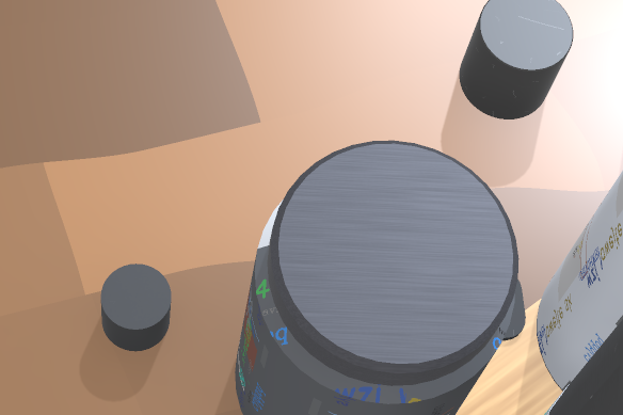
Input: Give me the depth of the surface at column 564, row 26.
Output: 22.6 inches
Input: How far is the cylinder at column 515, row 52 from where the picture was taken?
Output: 22.3 inches
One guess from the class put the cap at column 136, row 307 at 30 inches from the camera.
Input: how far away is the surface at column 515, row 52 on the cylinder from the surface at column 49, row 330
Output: 7.4 inches
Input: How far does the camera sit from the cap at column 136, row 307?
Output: 20.9 inches
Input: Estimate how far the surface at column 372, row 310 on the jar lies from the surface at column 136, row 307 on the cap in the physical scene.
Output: 4.8 inches
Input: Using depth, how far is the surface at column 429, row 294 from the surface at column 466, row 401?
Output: 4.9 inches
